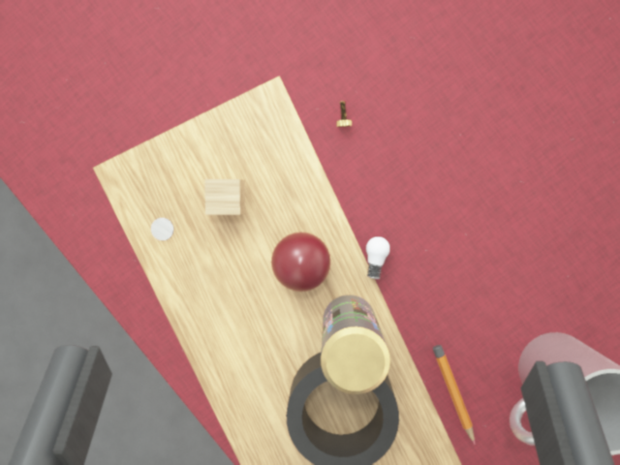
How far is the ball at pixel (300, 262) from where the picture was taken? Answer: approximately 49.5 cm
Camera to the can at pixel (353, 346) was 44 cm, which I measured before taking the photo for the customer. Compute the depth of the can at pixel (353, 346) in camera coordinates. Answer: 44 cm
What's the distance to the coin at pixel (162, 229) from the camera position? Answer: approximately 57.7 cm
